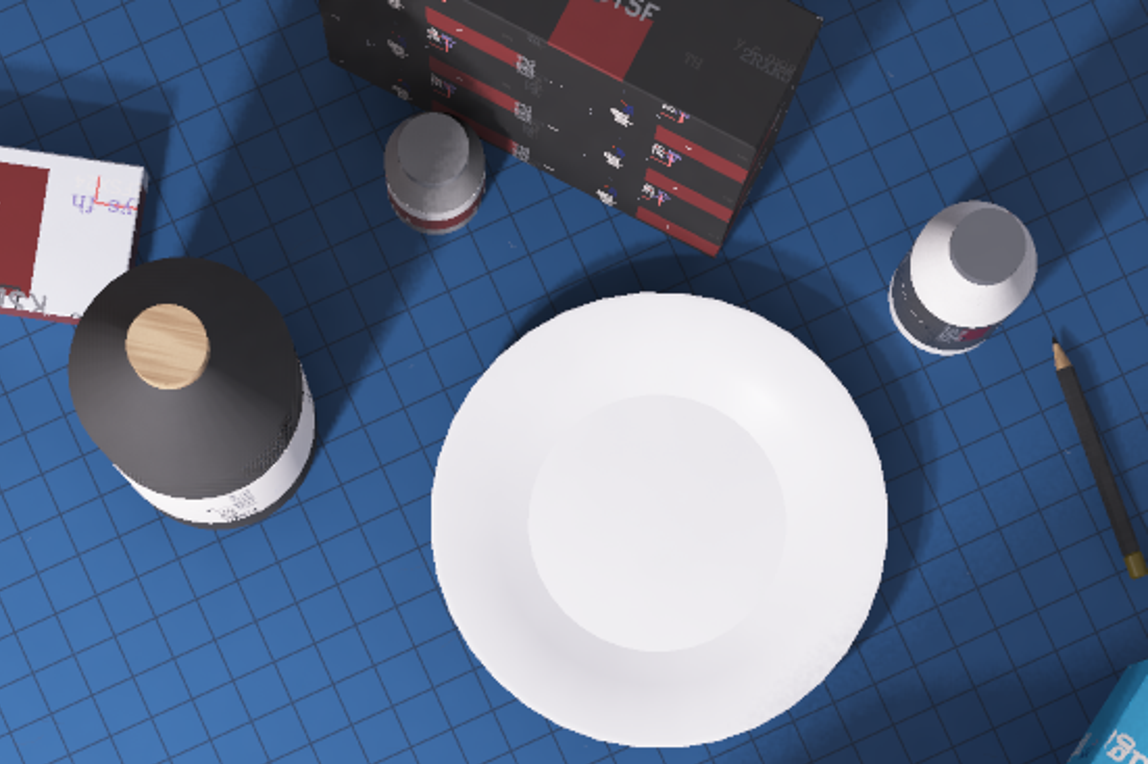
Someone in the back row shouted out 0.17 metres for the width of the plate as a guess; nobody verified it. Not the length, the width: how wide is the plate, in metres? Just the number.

0.2

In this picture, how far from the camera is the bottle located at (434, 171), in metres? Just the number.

1.8

